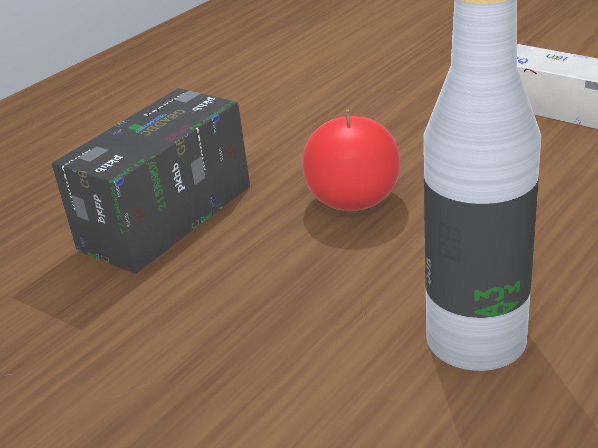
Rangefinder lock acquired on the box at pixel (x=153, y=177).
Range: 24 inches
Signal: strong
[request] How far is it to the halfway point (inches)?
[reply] 12 inches
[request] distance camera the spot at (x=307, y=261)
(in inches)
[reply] 24 inches
